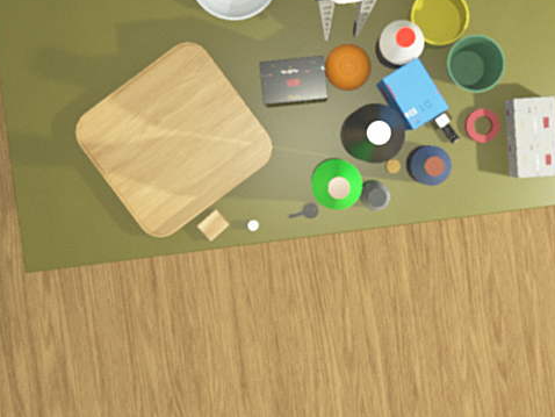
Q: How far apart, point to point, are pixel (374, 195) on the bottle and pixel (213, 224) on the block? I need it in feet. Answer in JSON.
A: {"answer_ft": 0.9}
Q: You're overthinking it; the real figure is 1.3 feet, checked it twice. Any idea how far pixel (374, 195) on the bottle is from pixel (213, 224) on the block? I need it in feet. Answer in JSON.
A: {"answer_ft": 1.3}
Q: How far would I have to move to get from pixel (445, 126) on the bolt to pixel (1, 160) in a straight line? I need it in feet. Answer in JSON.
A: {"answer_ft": 5.8}
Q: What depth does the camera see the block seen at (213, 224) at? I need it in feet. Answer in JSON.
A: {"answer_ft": 7.9}
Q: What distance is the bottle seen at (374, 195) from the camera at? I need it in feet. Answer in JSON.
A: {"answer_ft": 7.3}
